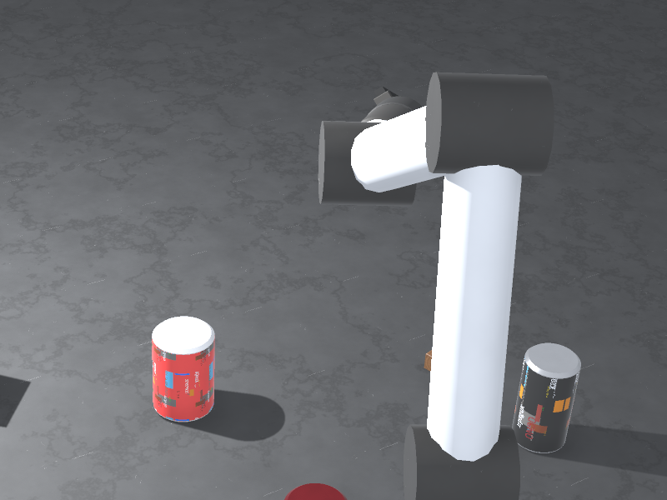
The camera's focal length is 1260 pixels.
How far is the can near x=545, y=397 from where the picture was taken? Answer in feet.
4.8
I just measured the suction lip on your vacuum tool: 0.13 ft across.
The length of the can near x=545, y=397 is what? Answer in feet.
0.4
